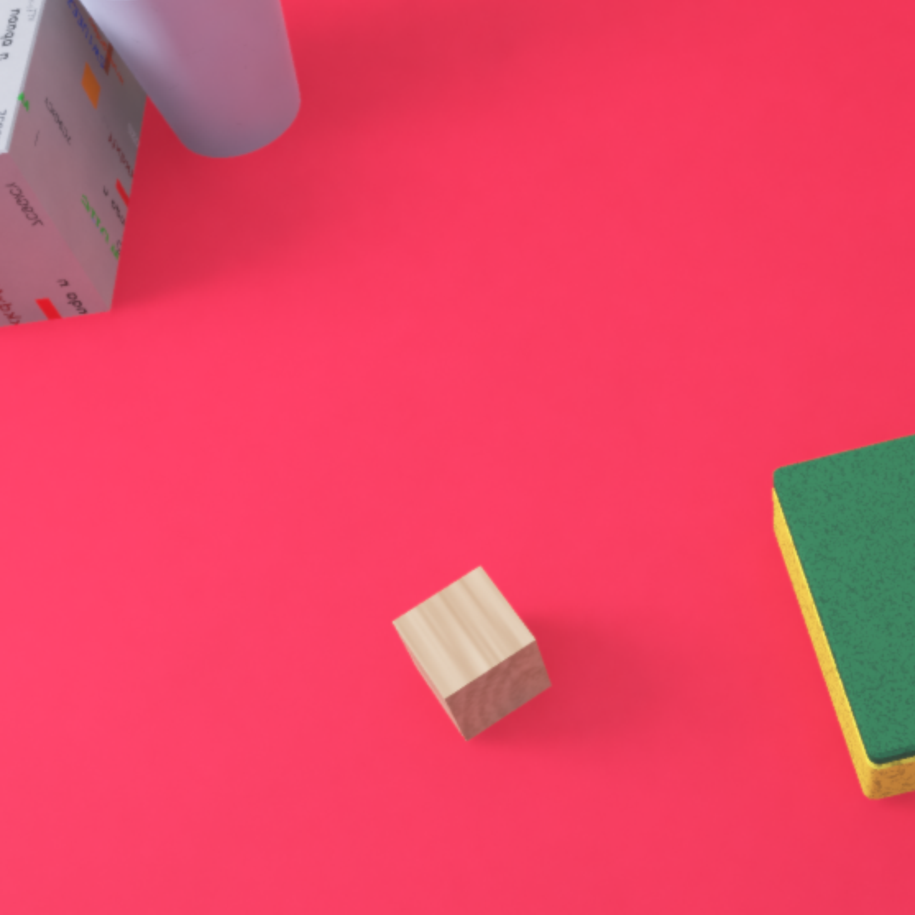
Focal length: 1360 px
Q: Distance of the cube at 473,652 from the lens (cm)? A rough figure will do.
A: approximately 36 cm
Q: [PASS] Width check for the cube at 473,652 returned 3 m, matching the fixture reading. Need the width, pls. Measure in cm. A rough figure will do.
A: Roughly 3 cm. The 3 m figure must have the wrong number or unit.
